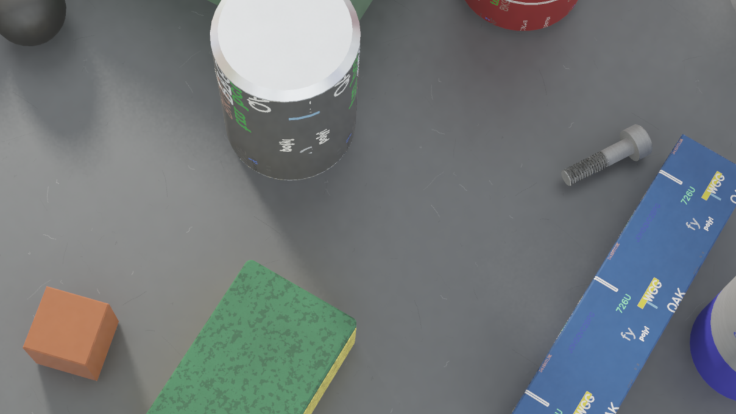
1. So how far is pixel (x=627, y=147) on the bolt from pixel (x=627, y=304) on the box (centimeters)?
10.1
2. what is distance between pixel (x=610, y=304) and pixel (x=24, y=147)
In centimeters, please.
33.4
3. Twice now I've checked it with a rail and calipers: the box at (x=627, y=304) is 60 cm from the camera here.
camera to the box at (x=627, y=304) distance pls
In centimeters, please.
60
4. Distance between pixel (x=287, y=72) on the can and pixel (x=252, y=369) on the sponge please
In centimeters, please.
13.7
